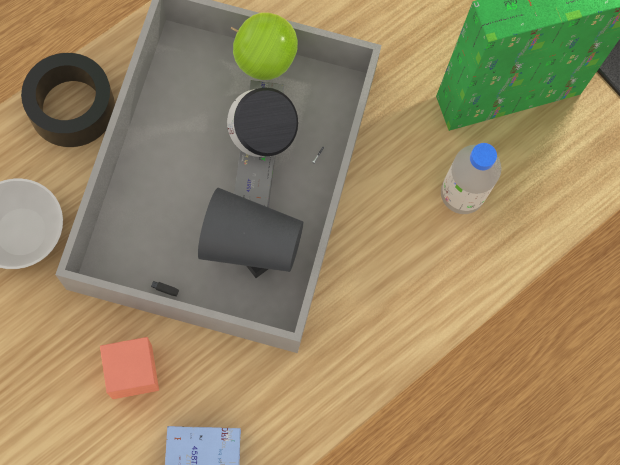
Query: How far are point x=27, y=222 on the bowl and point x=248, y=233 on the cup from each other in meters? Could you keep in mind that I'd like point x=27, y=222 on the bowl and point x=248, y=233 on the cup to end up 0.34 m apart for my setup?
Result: 0.3 m
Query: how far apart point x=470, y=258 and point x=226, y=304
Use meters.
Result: 0.32 m
